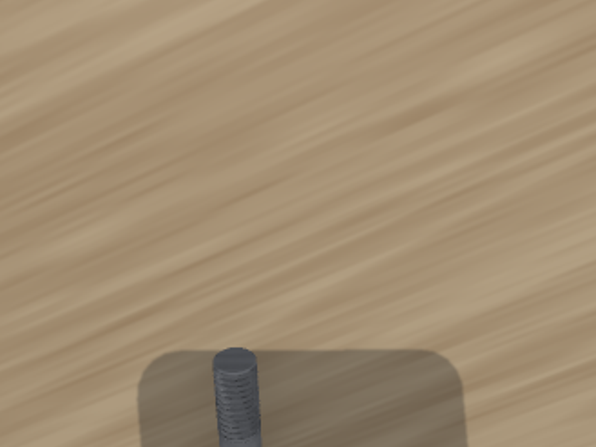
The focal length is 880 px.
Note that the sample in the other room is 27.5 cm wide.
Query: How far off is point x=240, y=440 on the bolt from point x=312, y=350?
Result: Roughly 1.5 cm in a straight line.
